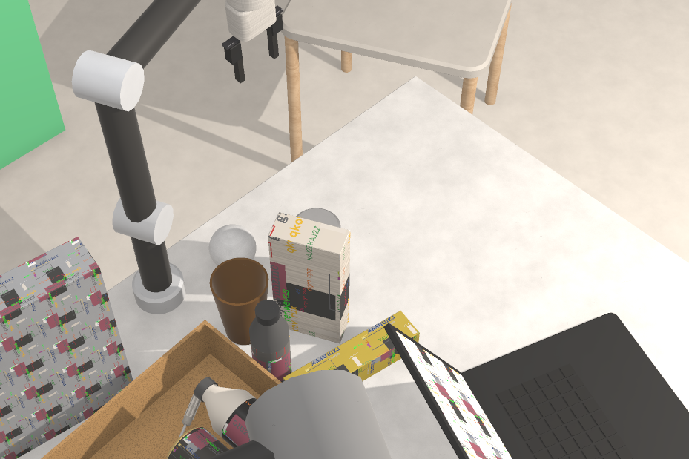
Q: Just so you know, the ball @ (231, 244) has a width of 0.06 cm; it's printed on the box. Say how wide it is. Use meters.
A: I think there's been a mix-up: it looks like 0.06 metres, not 0.06 cm.
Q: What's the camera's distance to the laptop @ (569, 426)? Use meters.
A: 1.34 metres.
